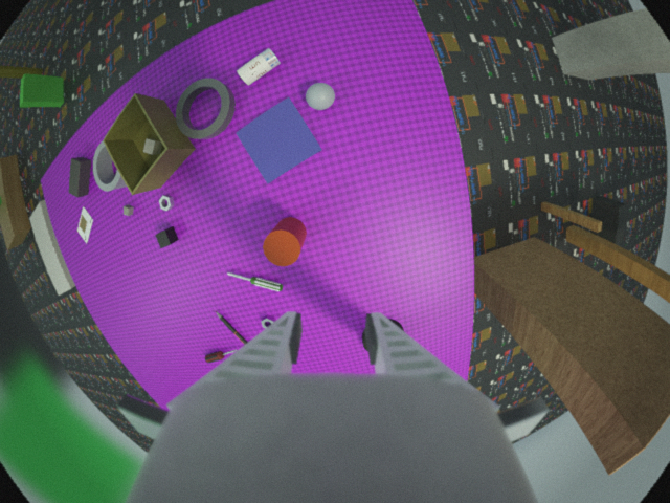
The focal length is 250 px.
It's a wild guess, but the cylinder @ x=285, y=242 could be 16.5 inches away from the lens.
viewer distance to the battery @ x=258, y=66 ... 11.1 inches
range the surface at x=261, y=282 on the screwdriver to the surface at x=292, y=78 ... 13.9 inches
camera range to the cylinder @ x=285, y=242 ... 13 inches
